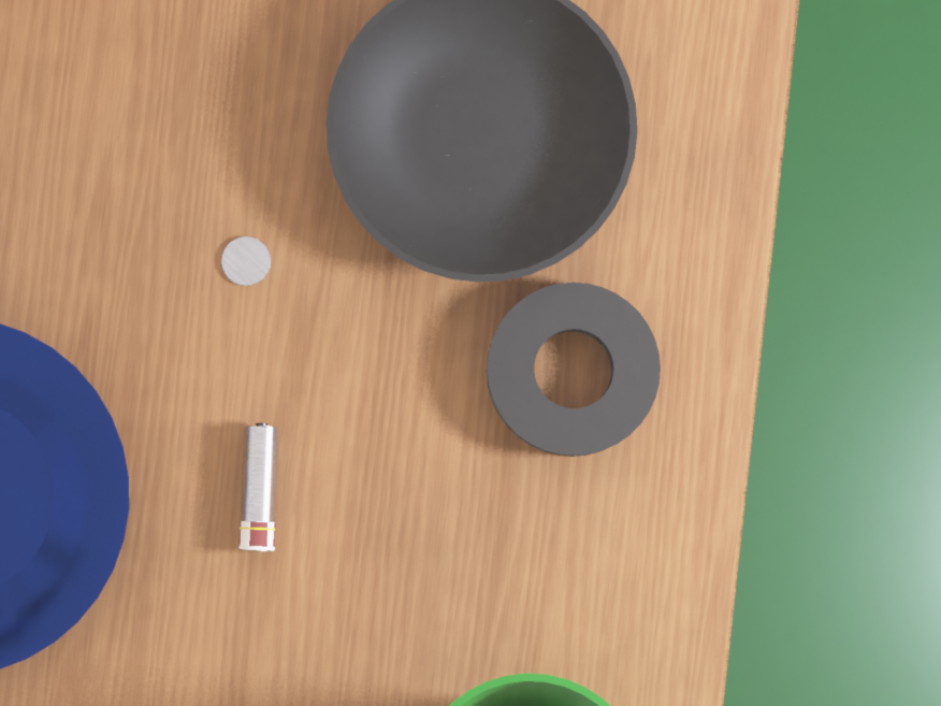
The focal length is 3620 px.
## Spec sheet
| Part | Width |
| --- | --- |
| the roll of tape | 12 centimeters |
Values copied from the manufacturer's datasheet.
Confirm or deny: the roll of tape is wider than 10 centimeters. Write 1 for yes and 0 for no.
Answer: 1
